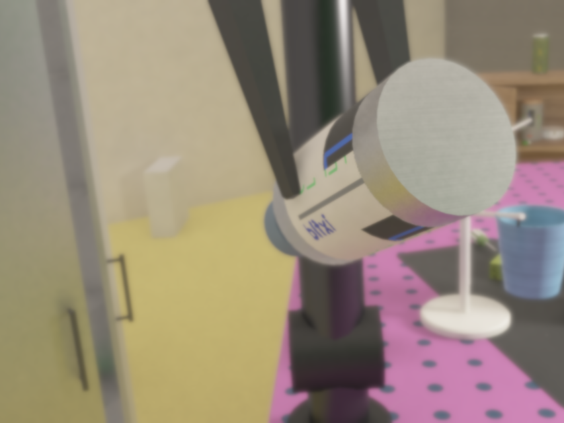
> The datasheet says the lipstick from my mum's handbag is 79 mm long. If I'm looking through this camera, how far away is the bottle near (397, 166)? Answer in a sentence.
I'd estimate 196 mm.
